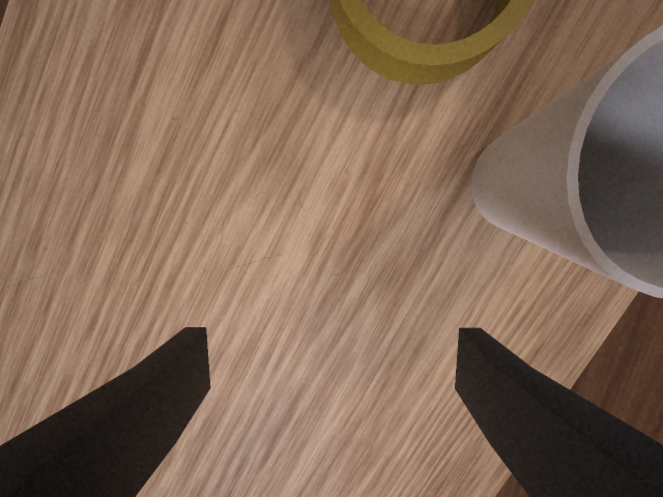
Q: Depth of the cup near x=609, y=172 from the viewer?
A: Close to 0.146 m.
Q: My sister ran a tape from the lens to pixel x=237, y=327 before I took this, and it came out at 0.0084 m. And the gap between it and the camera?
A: I think there's been a mix-up: it looks like 0.185 m, not 0.0084 m.
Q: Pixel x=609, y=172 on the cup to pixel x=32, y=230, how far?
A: Straight line: 0.299 m.
